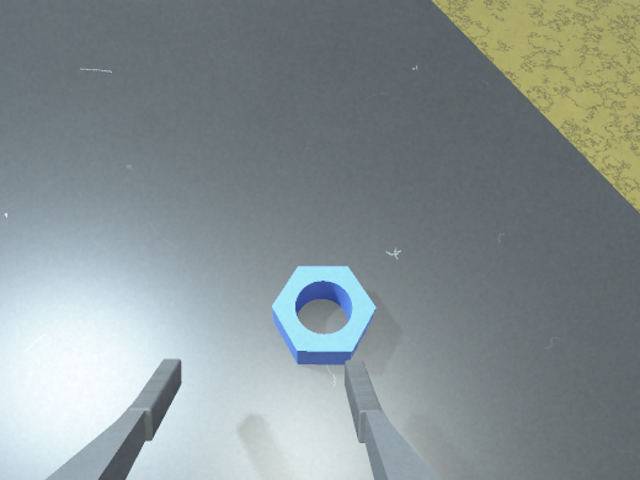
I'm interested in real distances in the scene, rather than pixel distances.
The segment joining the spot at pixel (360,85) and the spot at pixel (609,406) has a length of 21.4 cm.
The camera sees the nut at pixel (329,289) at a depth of 21.5 cm.
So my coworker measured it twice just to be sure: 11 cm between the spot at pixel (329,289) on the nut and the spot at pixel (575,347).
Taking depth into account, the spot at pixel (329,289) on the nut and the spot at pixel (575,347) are 11 cm apart.
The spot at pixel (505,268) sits 23.2 cm from the camera.
